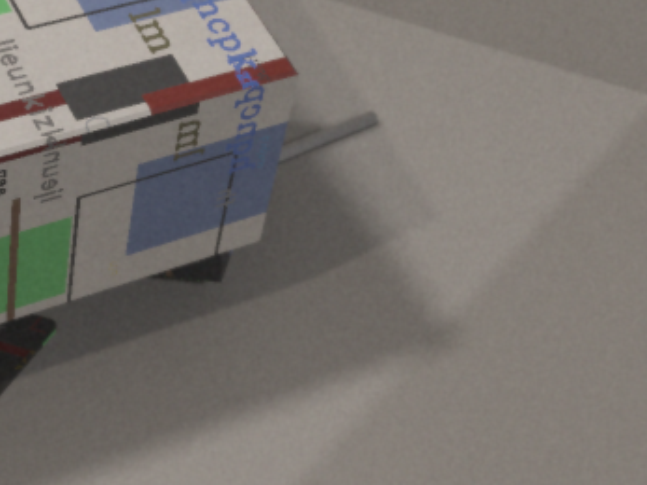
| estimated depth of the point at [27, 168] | 30 centimetres. |
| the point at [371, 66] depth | 48 centimetres. |
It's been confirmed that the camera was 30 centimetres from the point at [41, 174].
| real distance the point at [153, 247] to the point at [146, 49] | 5 centimetres. |
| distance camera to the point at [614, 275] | 39 centimetres. |
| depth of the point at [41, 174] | 30 centimetres. |
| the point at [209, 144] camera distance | 32 centimetres. |
